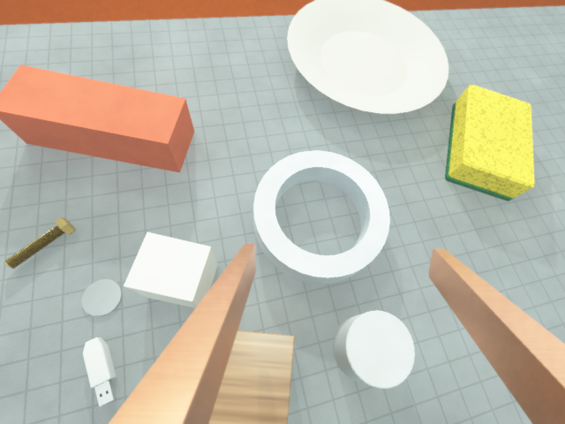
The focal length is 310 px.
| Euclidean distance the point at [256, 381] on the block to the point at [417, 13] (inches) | 17.9 |
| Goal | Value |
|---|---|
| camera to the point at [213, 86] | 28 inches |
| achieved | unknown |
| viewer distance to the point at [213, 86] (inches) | 12.3 |
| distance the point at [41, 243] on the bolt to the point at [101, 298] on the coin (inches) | 2.3 |
